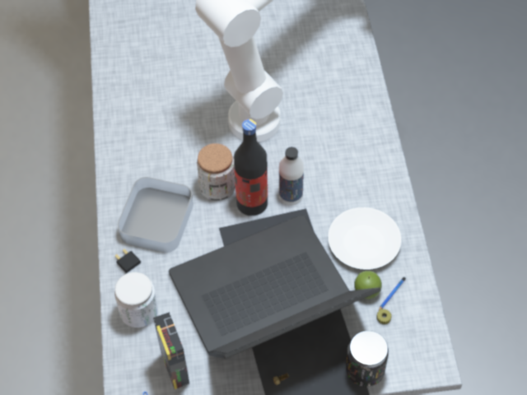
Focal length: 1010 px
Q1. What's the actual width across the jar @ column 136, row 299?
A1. 0.08 meters

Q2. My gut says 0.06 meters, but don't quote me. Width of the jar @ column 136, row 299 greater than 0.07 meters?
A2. Yes

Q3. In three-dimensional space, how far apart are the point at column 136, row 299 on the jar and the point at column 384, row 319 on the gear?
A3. approx 0.54 meters

